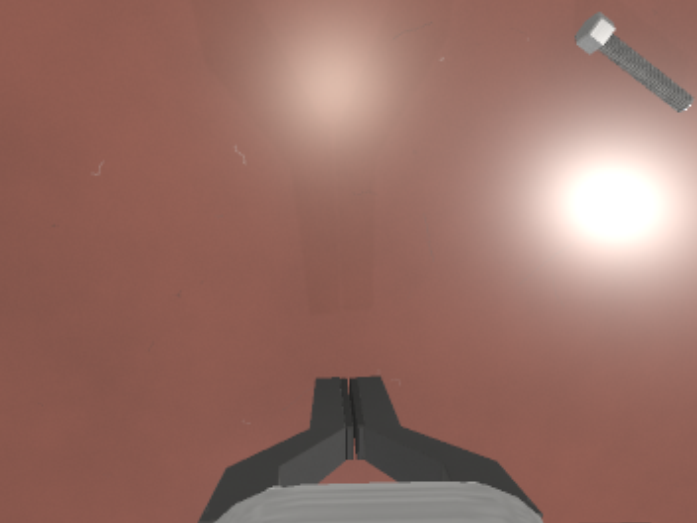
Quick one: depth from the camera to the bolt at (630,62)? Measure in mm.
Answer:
about 155 mm
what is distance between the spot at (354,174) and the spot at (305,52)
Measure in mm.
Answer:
about 34 mm
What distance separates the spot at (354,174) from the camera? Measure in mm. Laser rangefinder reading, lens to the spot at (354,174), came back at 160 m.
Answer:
About 160 mm, going by the photo. Is 160 m a typo?
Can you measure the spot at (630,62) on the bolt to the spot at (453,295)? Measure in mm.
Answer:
about 76 mm
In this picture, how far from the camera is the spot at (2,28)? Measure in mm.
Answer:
about 139 mm
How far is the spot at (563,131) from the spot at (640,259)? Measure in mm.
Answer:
about 47 mm
